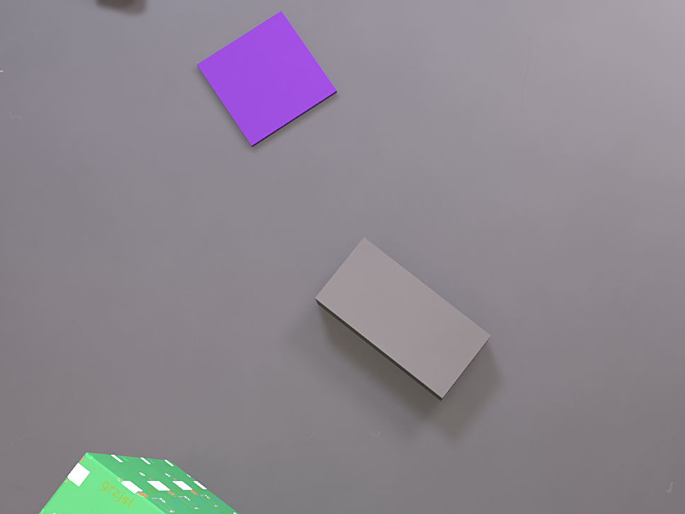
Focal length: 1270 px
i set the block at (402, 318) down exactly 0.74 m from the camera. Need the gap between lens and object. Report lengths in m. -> 0.74 m
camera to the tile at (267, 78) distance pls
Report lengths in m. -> About 0.789 m
